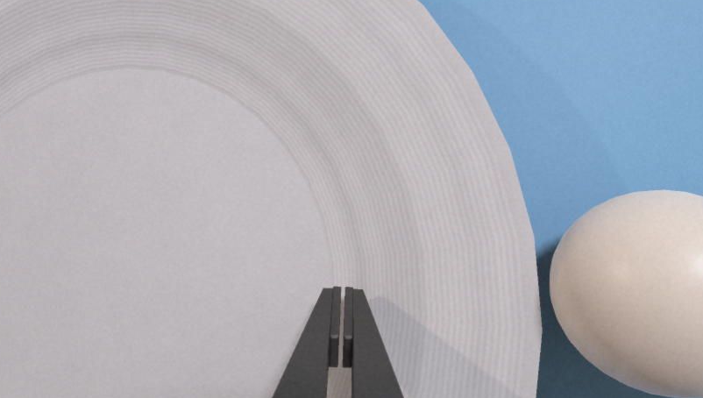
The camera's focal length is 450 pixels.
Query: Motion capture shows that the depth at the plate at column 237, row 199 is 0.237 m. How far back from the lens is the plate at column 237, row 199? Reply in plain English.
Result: Depth: 0.237 m.
